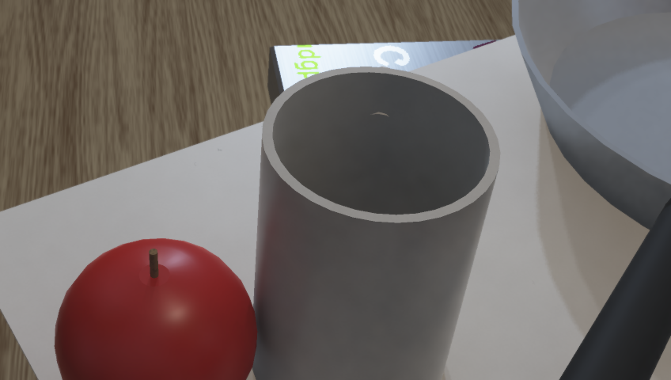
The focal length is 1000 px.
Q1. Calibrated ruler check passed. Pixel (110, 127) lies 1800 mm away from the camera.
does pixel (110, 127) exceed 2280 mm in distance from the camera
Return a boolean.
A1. False

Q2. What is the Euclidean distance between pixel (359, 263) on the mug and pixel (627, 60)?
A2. About 317 mm.

